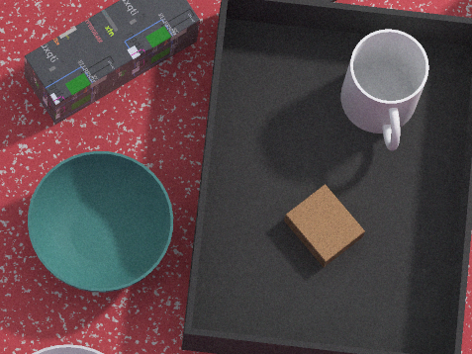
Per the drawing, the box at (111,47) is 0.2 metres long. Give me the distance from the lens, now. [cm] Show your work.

Actual size ≈ 20.0 cm (from the question)
Edges: (36, 92), (188, 3)
Size in pixels = sqrt((188 - 36)^2 + (92 - 3)^2) = 176 px
Focal length ≈ 2890 px
Distance = focal length * actual size / size in pixels = 2890 * 20.0 / 176 = 328.4 cm
